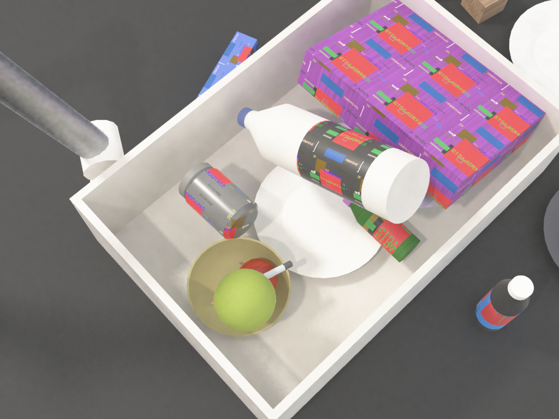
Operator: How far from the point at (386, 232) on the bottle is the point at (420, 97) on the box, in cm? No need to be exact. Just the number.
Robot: 20
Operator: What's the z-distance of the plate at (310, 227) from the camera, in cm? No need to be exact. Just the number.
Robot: 115
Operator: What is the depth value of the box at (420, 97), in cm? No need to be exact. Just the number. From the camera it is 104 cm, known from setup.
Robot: 104
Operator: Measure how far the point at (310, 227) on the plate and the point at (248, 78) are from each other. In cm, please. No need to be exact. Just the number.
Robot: 25
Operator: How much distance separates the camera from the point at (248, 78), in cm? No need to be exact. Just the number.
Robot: 110
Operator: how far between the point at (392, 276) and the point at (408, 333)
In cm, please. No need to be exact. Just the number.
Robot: 9
